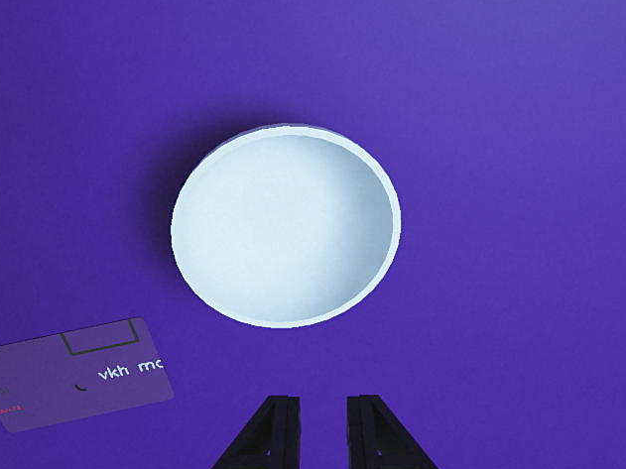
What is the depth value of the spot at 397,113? About 23.1 centimeters.
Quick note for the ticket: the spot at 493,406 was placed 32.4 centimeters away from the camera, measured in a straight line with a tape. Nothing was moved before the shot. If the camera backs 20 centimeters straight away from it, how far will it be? 52.4 centimeters.
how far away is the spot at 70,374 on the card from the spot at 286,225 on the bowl About 13.1 centimeters.
